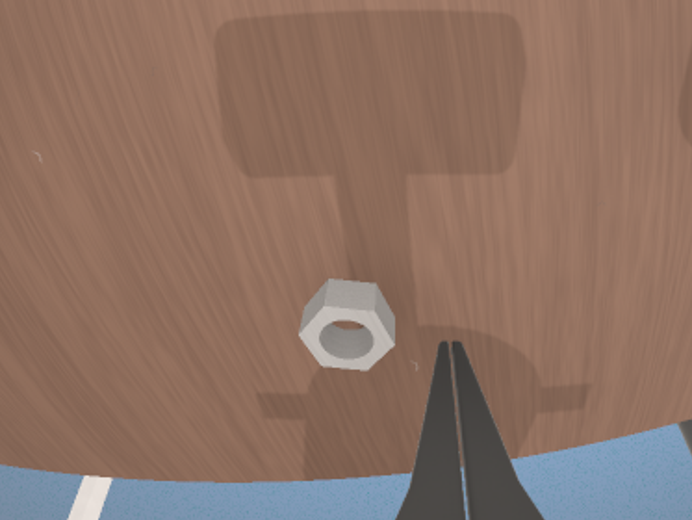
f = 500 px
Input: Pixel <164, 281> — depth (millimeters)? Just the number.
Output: 121
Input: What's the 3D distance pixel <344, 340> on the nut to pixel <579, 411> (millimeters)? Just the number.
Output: 81
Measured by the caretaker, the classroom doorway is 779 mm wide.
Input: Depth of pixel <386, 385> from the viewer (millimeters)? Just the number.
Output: 136
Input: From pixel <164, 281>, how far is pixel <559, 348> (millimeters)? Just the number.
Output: 105
